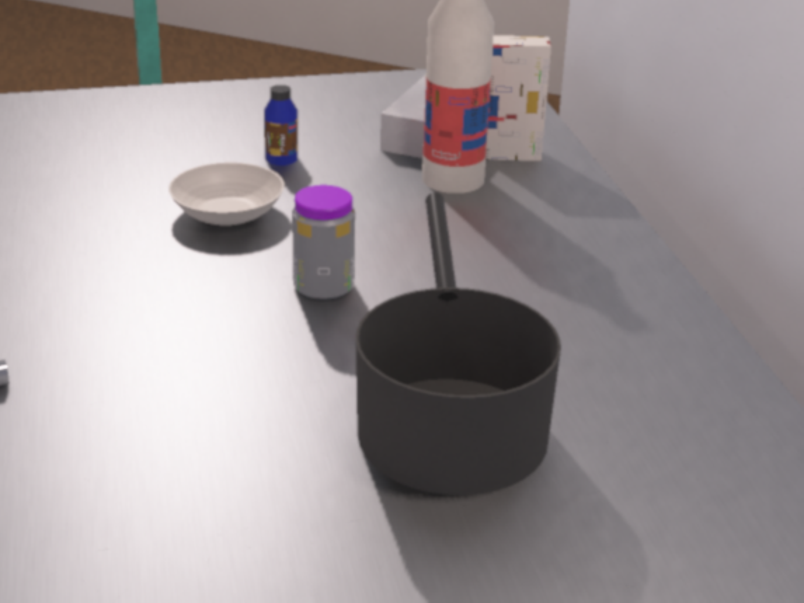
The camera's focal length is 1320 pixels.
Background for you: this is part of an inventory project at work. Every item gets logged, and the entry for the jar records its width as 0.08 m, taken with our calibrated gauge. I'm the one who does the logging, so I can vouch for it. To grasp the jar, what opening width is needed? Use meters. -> It's 0.08 meters.
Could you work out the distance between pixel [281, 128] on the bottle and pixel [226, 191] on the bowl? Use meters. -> Straight line: 0.15 meters.
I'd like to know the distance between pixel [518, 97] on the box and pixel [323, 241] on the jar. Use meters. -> 0.54 meters
